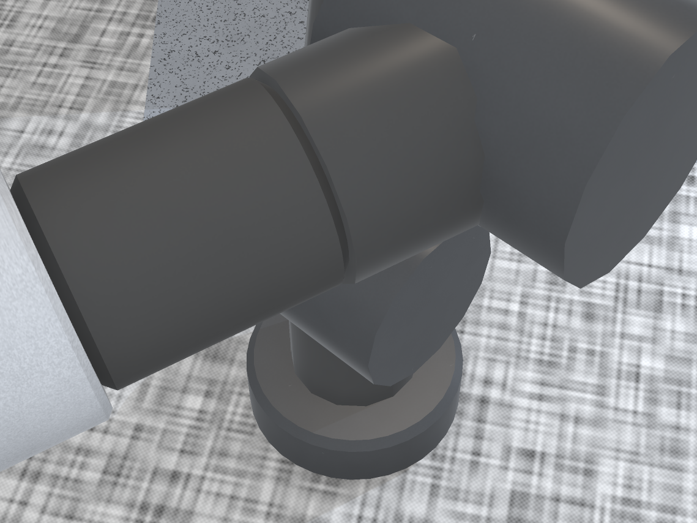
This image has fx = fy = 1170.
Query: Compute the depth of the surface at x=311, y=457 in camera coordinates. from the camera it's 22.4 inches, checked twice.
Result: 22.4 inches
